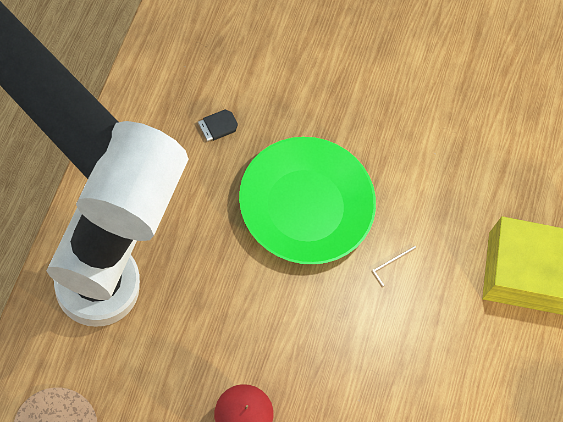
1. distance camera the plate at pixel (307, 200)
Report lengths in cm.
148.4
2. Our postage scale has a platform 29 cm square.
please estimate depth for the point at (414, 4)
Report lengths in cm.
161
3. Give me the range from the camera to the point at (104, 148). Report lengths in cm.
107.1
